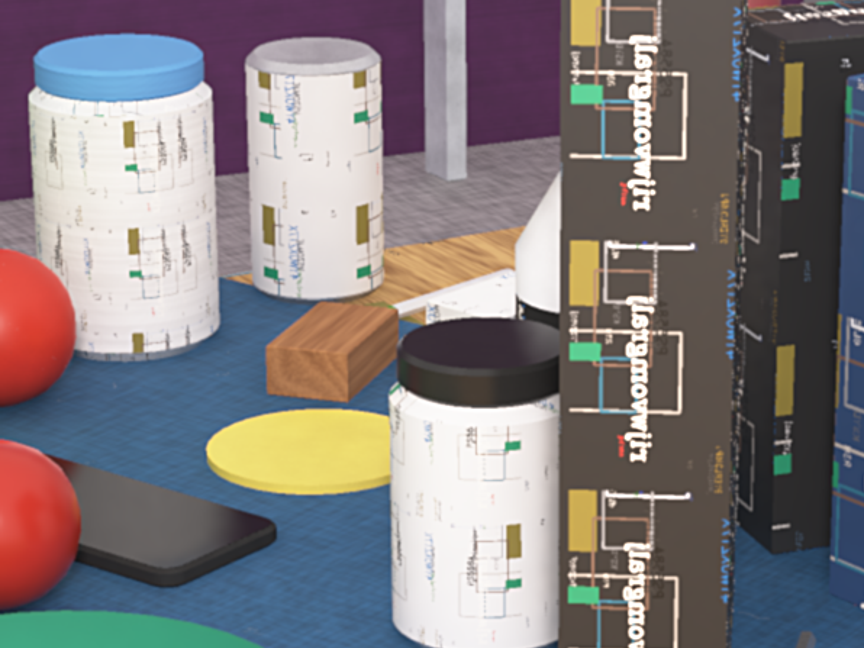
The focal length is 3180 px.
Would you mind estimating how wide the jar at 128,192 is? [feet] Around 0.3 ft, I'd say.
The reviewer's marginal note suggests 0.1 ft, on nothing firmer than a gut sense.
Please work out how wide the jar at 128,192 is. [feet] It measures about 0.3 ft.
